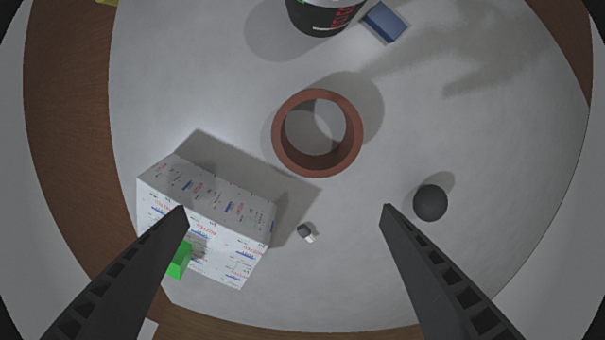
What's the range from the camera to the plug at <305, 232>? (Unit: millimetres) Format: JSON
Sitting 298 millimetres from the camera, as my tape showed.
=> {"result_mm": 298}
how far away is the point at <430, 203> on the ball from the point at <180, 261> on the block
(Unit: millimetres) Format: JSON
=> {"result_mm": 326}
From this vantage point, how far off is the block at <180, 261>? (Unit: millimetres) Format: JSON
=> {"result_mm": 193}
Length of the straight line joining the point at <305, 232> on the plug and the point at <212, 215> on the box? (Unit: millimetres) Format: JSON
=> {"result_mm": 145}
